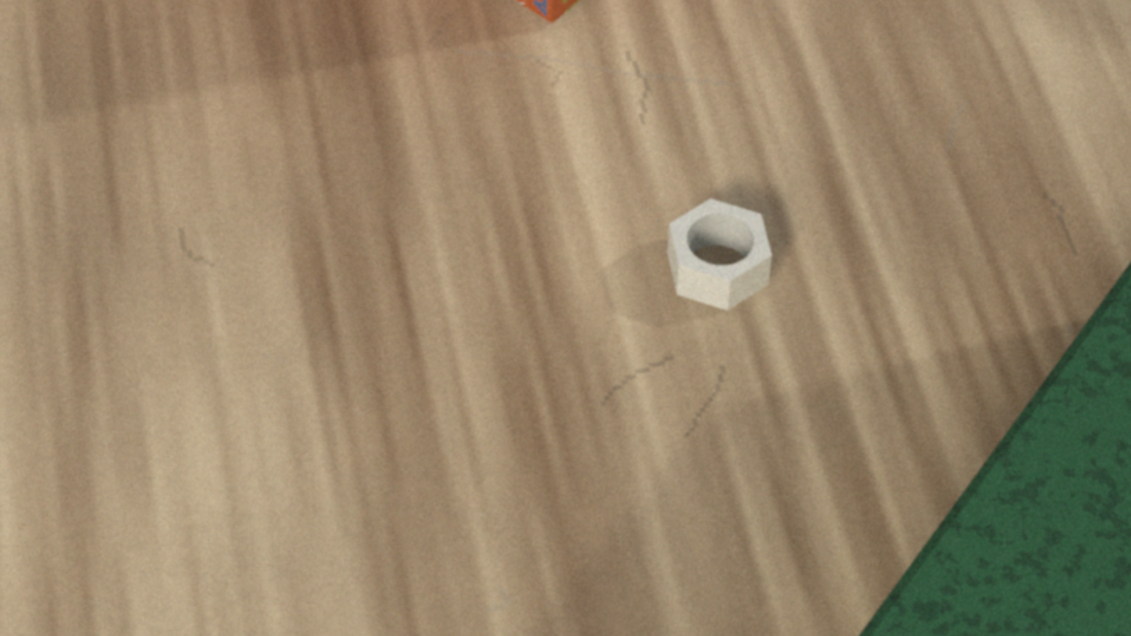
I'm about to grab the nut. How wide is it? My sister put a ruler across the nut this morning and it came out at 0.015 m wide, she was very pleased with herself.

0.015 m

